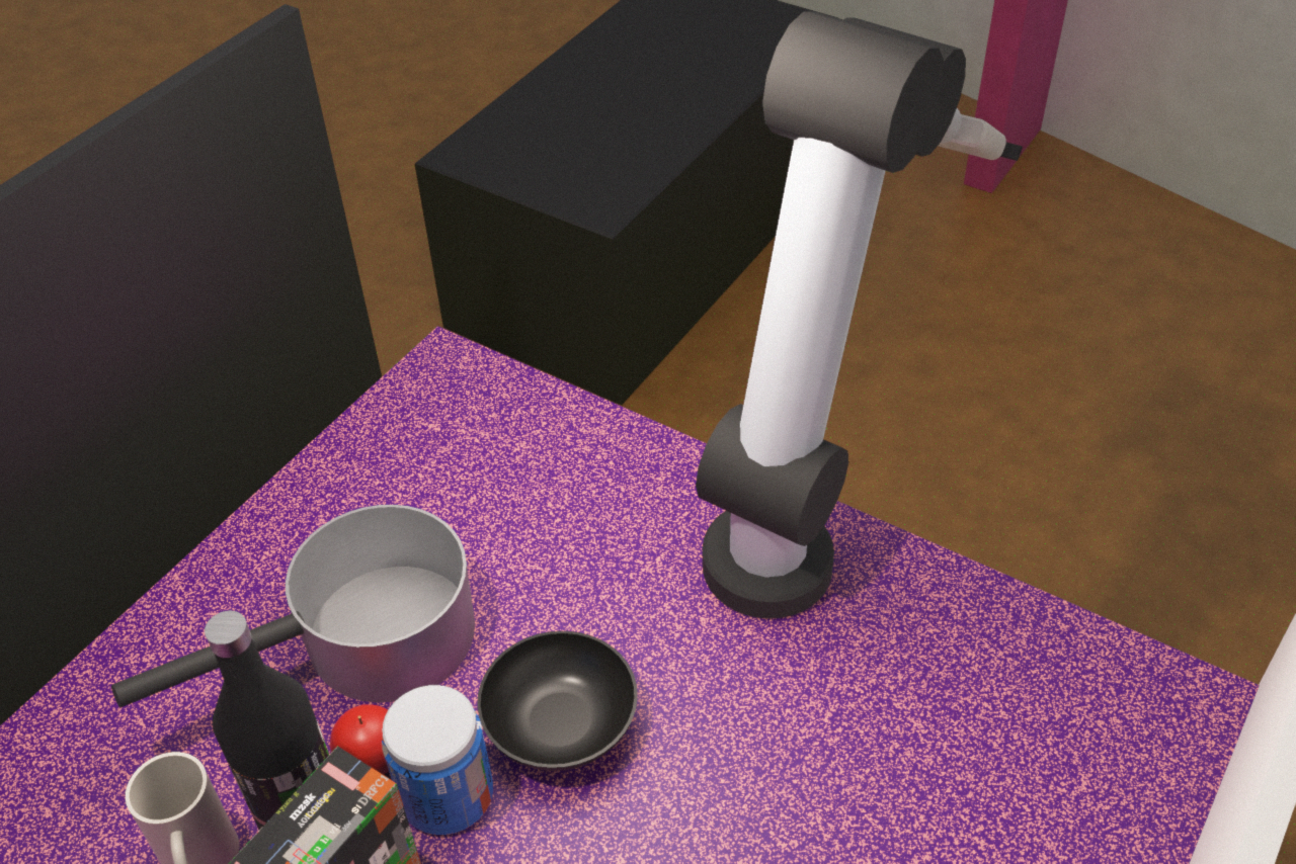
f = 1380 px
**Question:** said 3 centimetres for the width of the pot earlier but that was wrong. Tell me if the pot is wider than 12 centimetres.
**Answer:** yes

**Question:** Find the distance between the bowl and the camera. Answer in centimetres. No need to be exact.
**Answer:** 131

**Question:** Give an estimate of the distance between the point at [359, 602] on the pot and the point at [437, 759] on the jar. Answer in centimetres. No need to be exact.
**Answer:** 30

